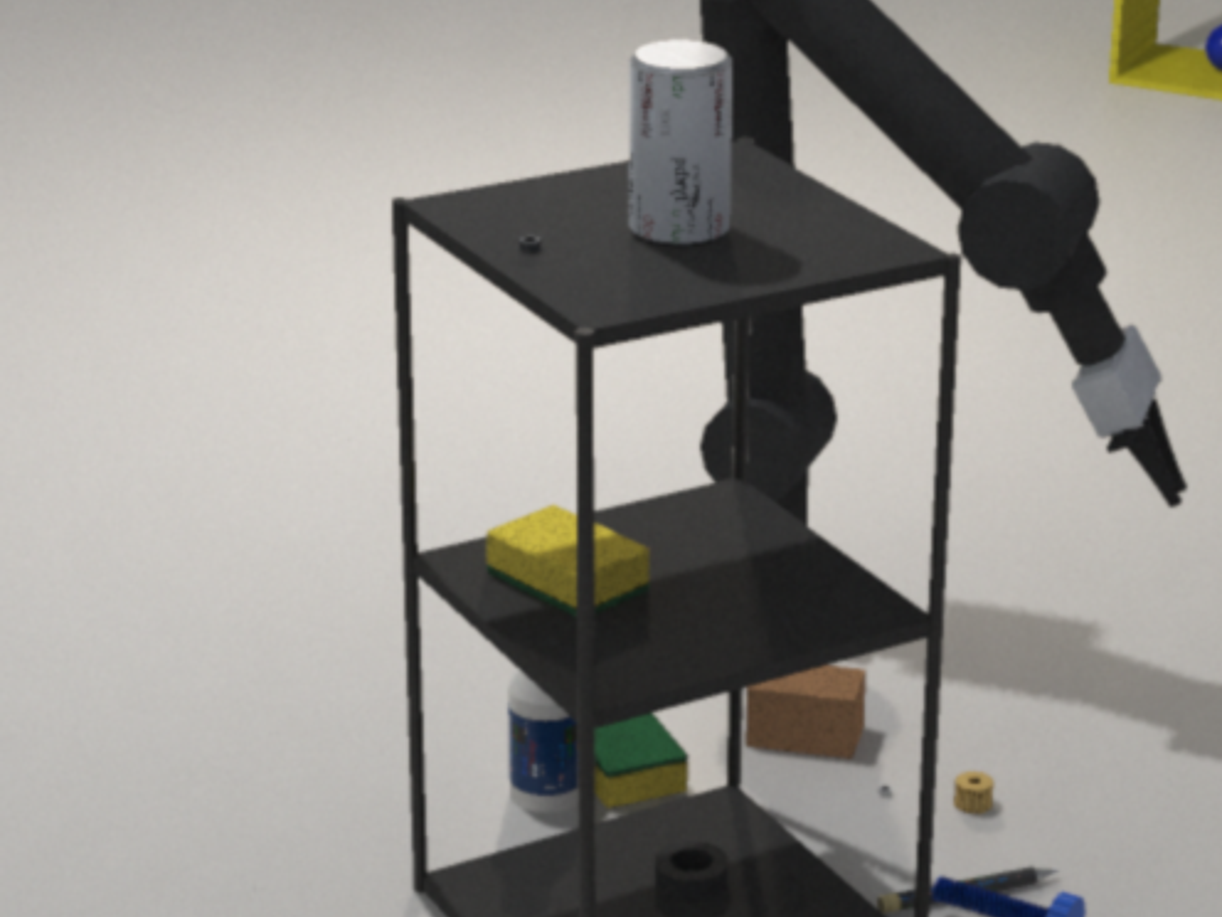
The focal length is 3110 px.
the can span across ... 0.06 m.
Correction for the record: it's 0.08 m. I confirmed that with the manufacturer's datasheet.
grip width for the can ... 0.08 m.
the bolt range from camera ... 2.85 m.
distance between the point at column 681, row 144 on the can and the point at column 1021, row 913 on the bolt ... 0.81 m.
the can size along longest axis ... 0.16 m.
